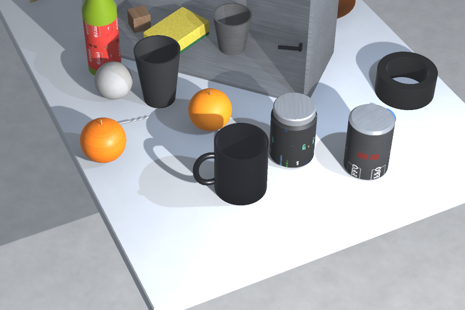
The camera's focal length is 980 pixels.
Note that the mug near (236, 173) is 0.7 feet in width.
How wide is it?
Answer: No need to estimate: it's 0.7 feet.
